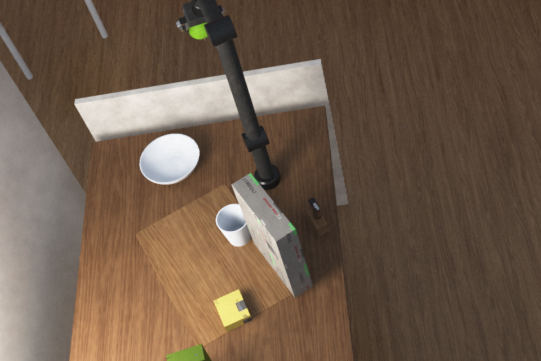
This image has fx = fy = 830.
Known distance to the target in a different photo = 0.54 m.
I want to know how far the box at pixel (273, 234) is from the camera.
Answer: Its depth is about 1.89 m.
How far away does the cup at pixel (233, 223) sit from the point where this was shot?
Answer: About 2.24 m from the camera.
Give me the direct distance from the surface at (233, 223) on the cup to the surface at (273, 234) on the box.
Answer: 0.37 m
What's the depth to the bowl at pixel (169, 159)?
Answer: It's roughly 2.44 m from the lens.
